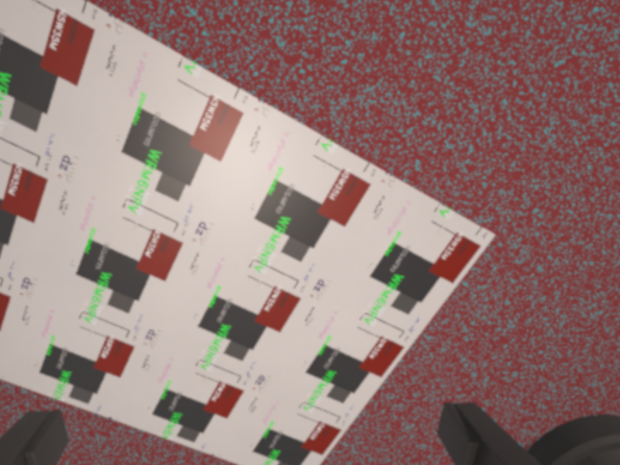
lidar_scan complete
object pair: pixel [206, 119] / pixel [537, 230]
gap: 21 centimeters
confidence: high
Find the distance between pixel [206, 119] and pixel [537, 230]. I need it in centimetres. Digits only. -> 21
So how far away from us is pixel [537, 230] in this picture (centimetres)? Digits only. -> 25.6
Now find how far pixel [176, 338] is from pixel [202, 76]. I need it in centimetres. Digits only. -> 16.1
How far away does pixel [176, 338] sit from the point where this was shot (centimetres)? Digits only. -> 24.3
